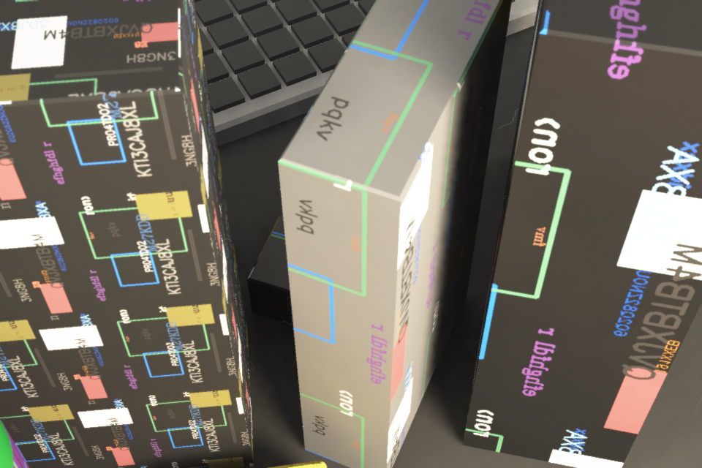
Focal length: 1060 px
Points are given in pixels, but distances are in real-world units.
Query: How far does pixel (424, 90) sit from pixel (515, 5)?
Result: approximately 27.7cm
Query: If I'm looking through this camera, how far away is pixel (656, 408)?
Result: approximately 42.5cm
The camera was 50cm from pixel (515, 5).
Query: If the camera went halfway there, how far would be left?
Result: 25cm
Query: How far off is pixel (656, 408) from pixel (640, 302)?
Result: approximately 11.6cm
